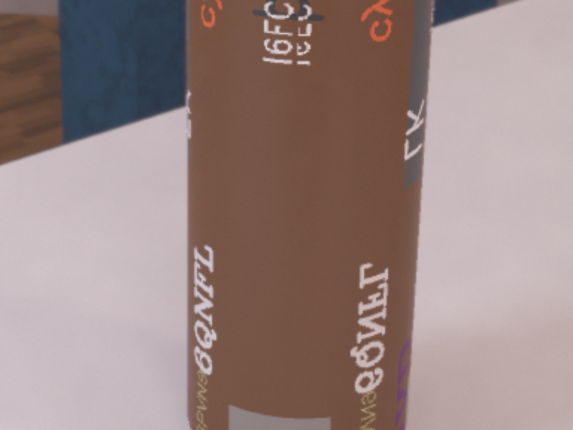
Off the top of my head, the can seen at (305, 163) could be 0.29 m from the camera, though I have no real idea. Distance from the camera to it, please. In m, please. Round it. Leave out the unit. 0.36
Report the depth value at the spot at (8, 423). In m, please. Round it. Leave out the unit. 0.42
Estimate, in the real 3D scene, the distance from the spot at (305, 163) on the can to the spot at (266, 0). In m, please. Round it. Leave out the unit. 0.04
